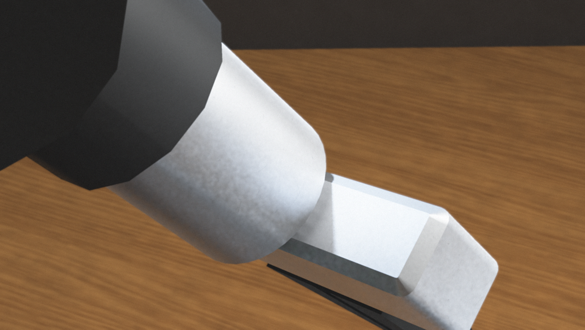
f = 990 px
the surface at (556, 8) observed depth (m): 2.875
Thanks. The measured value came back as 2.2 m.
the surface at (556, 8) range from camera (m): 2.2
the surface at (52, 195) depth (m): 1.822
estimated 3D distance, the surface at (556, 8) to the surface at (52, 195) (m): 1.171
